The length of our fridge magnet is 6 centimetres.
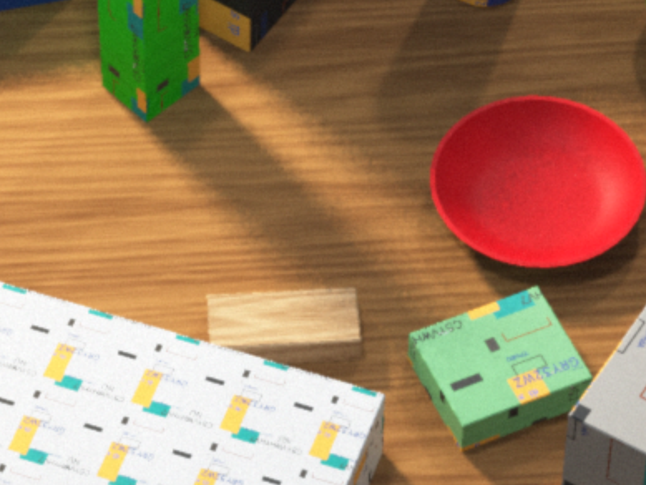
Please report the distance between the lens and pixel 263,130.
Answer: 249 centimetres
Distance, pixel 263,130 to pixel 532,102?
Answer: 16 centimetres
